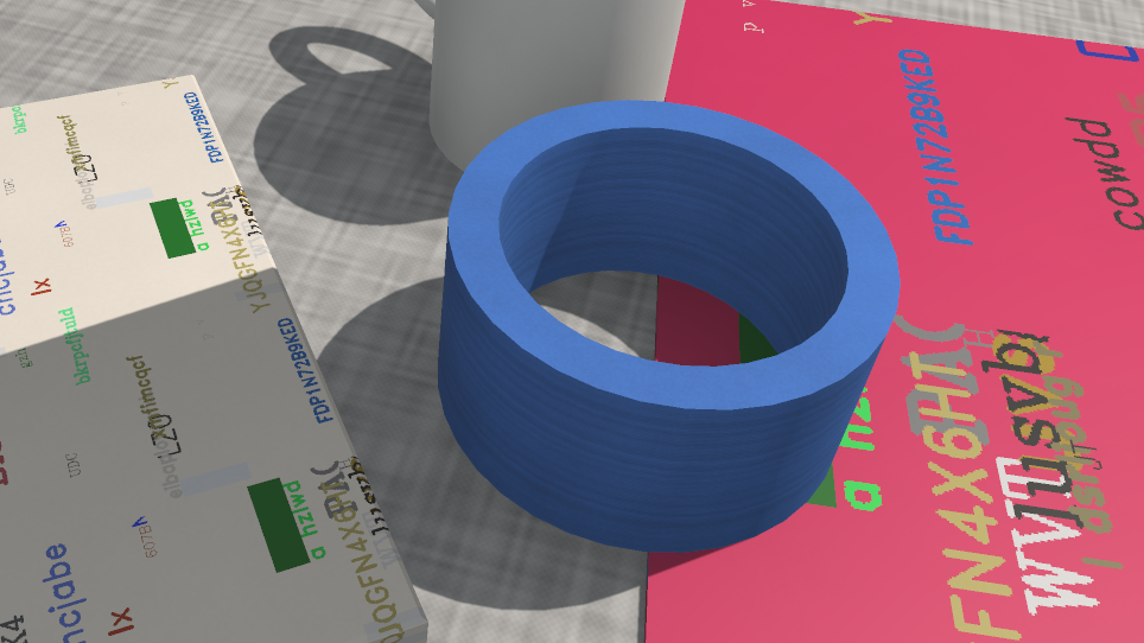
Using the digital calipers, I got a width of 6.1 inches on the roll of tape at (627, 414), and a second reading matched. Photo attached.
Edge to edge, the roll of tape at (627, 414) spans 6.1 inches.
